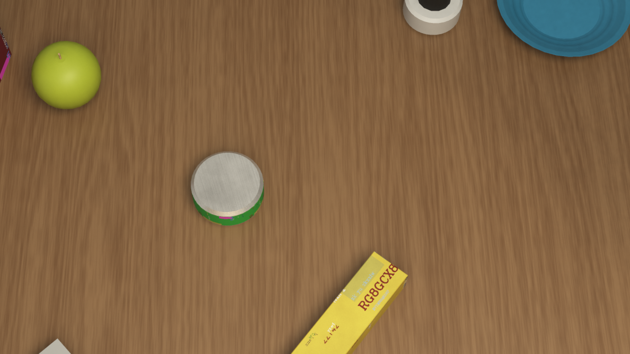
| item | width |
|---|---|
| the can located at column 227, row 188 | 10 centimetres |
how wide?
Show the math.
Actual size ≈ 10.0 cm, as given
No estimate is needed, so the answer is 10.0 cm.
